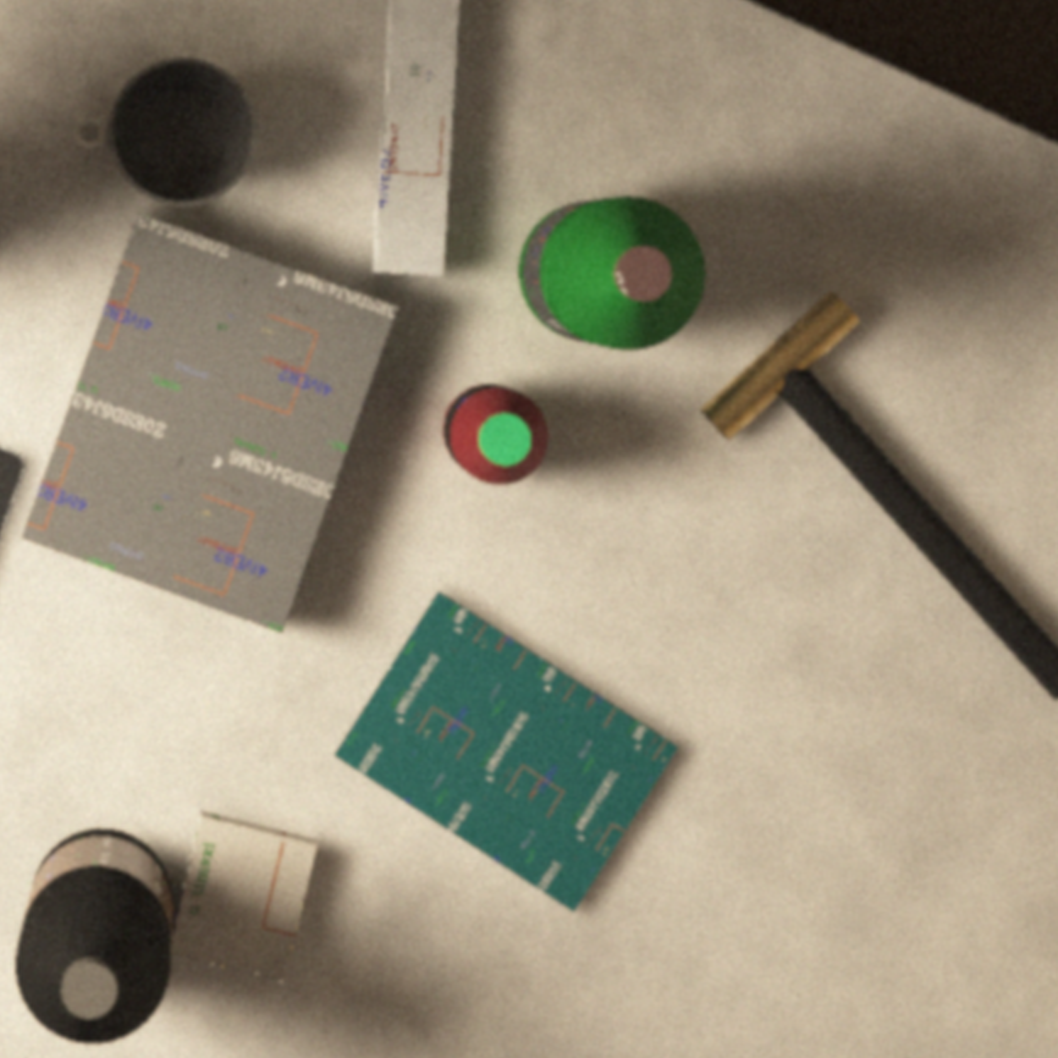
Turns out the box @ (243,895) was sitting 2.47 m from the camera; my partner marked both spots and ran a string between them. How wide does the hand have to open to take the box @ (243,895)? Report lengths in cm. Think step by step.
Distance from the camera = 247.0 cm (given)
Endpoints: (183, 881), (302, 910)
Span in the image = √((302 − 183)² + (910 − 881)²) = 122 px
Focal length ≈ 4030 px
True span = distance from the camera × span in the image ÷ focal length = 247.0 × 122 ÷ 4030 = 7.5 cm
